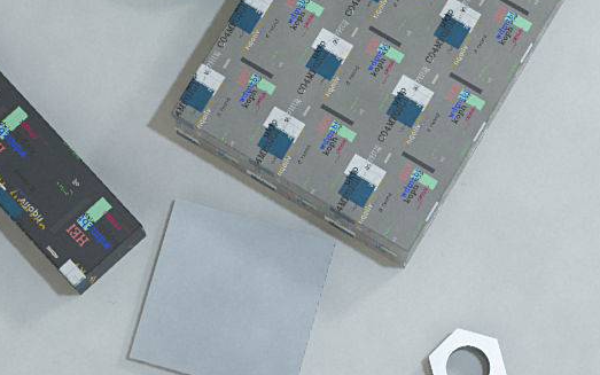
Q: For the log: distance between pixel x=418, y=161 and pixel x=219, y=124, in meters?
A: 0.11
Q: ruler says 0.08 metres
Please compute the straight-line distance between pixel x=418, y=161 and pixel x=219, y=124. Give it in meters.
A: 0.08
